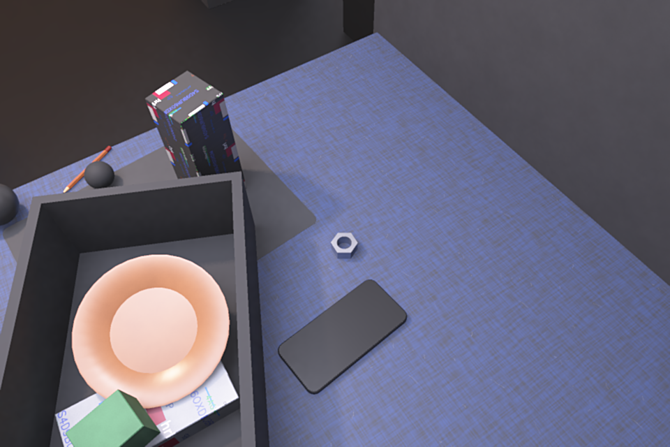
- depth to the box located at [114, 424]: 54 centimetres
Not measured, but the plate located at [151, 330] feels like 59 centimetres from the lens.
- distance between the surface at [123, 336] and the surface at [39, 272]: 13 centimetres
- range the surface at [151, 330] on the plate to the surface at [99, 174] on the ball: 29 centimetres
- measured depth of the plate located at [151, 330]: 64 centimetres
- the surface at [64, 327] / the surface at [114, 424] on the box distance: 21 centimetres
